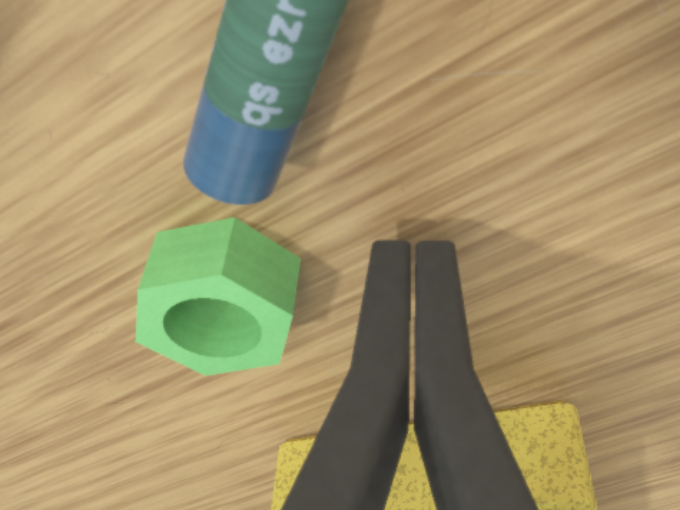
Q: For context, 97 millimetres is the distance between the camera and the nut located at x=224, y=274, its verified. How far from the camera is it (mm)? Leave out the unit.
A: 97
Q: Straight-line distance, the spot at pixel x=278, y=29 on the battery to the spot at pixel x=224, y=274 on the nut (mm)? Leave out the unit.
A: 37
